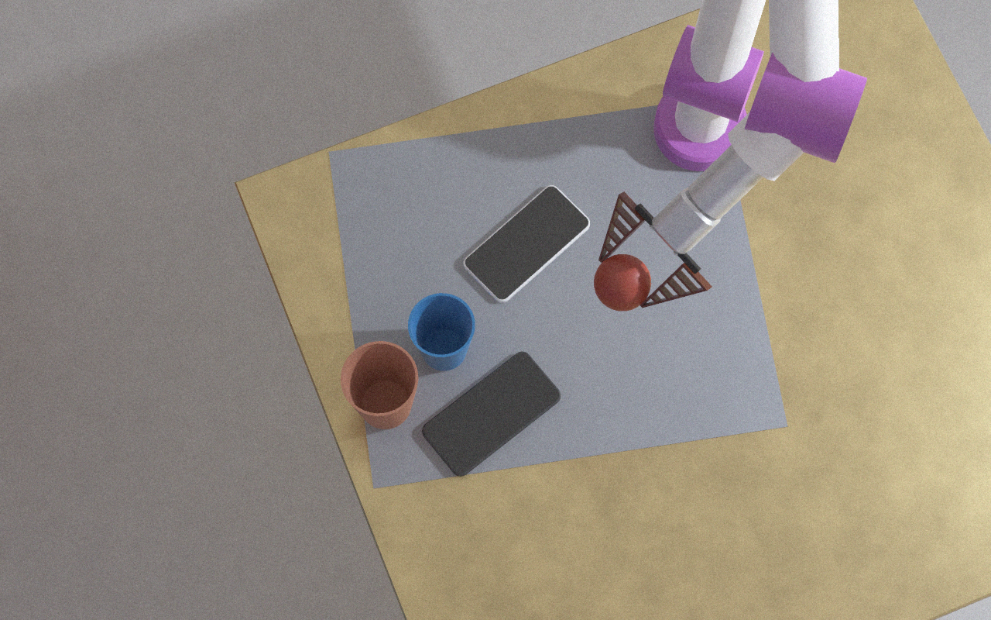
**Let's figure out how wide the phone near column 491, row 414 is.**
The phone near column 491, row 414: about 7 centimeters.

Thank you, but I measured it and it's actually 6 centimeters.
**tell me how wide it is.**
You said it's 6 centimeters.

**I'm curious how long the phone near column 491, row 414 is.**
12 centimeters end to end.

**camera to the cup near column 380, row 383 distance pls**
That's 168 centimeters.

